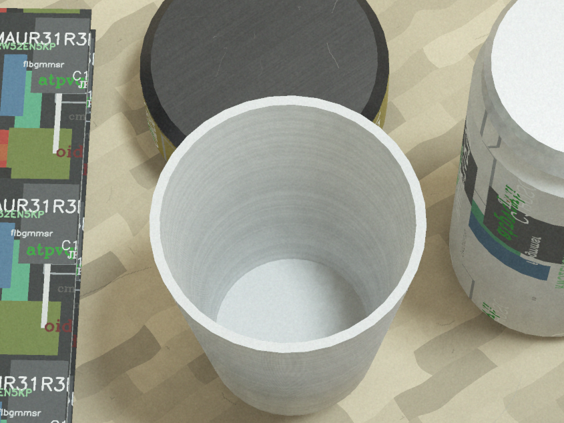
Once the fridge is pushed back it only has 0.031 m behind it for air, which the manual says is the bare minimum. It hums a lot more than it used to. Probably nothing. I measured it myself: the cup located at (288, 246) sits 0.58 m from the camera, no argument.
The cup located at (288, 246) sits 0.58 m from the camera.
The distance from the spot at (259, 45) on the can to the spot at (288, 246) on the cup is 0.052 m.
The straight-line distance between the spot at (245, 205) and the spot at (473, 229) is 0.057 m.
